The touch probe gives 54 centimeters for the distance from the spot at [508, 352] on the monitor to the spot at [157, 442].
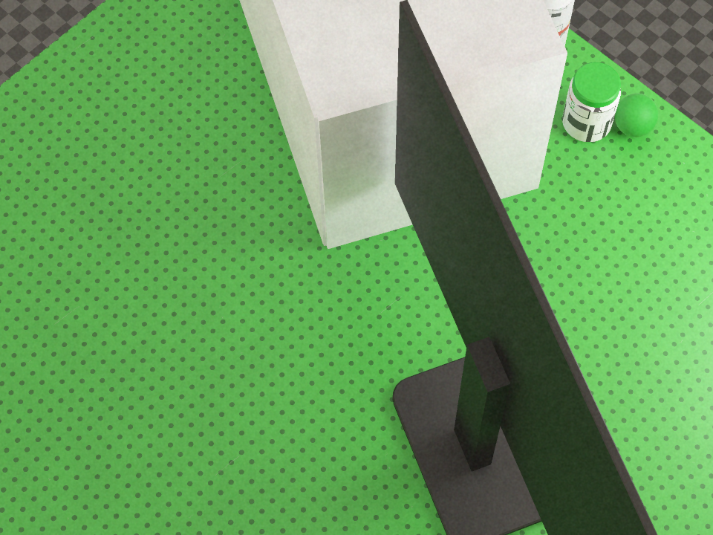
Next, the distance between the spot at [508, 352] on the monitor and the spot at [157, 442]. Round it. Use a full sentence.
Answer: The Euclidean distance from the spot at [508, 352] on the monitor to the spot at [157, 442] measures 54 centimeters.
